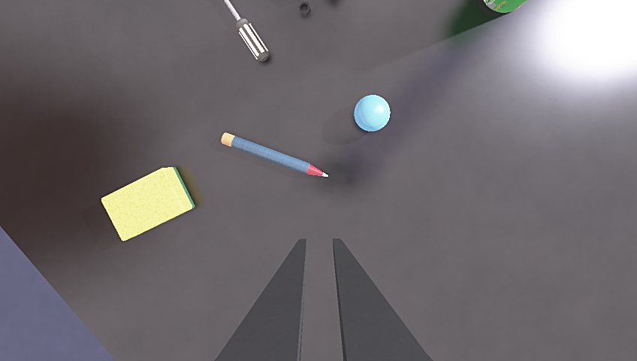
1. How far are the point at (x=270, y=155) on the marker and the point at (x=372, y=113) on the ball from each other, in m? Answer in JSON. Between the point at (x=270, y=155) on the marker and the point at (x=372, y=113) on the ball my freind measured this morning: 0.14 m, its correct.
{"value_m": 0.14}
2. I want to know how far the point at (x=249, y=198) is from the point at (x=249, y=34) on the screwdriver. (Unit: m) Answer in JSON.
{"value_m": 0.21}
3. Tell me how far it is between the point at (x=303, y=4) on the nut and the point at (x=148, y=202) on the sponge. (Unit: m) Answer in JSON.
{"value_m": 0.32}
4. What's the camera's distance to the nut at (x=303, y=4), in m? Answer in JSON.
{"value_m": 0.42}
